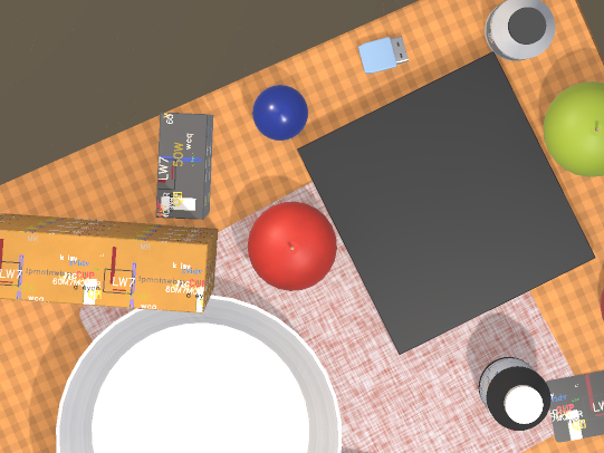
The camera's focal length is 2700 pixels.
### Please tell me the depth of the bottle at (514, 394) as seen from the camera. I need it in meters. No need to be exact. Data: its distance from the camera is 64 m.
That 64 m doesn't fit this picture. I'd estimate 2.2 m.

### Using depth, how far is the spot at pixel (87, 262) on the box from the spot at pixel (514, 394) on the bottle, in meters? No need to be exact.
0.4 m

